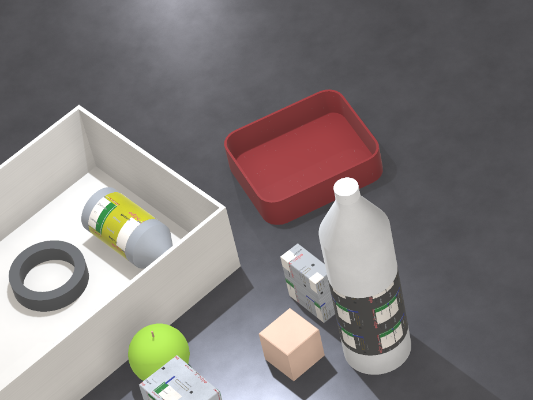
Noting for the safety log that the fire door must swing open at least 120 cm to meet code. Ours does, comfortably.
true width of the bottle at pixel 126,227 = 7 cm
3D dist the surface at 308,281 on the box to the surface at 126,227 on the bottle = 28 cm
